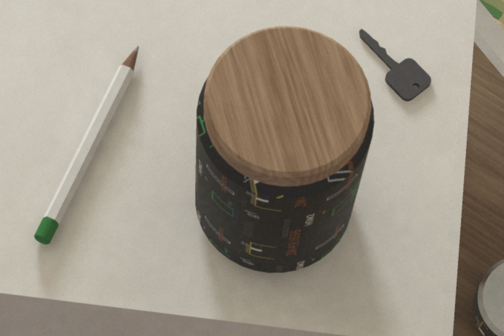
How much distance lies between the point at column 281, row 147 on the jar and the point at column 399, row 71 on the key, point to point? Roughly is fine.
about 19 centimeters
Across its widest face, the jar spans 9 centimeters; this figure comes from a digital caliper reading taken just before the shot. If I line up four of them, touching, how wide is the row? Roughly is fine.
36 centimeters
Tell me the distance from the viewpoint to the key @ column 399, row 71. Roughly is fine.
about 95 centimeters
